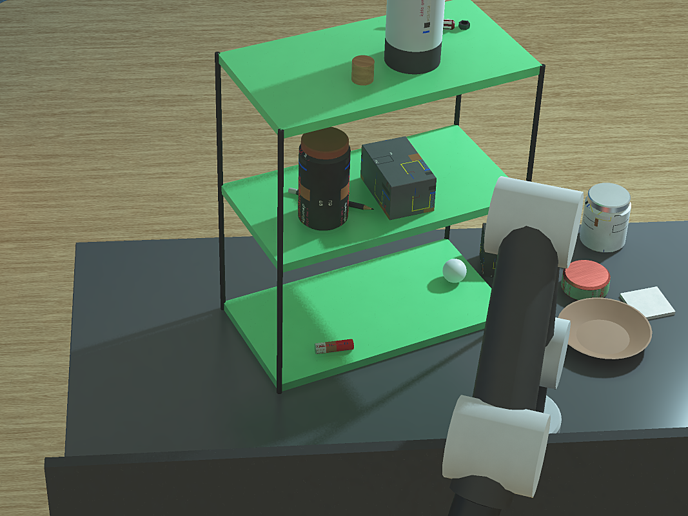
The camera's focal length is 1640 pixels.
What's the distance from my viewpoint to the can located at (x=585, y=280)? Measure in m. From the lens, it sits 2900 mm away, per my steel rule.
2.9 meters, going by the figure you gave.
